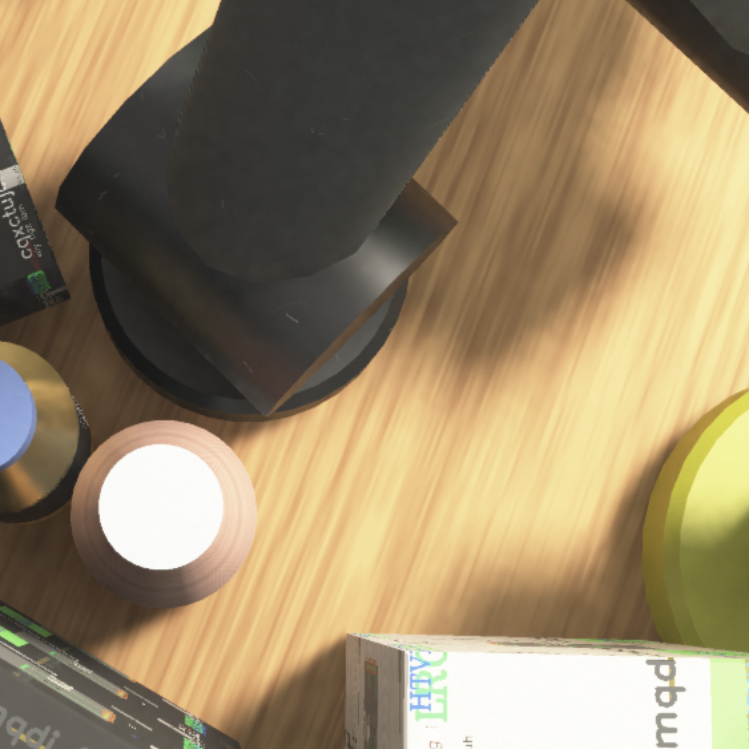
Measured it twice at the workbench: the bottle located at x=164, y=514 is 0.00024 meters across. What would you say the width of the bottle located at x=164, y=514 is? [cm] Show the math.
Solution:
0.00024 meters can't be right, so I'll go by the picture.
Distance ≈ 48.6 cm
Edge pixels: (71, 514), (256, 514)
Apparent size = 256 − 71 = 185 px
Focal length ≈ 1870 px
Real size = distance × apparent size / focal length = 48.6 × 185 / 1870 = 4.8 cm
